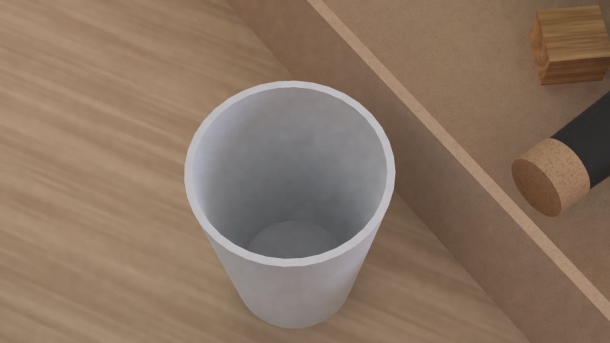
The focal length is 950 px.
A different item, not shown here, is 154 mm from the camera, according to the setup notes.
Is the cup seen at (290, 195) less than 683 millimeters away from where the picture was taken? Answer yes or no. Yes.
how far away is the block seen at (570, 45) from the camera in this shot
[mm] 469 millimeters.
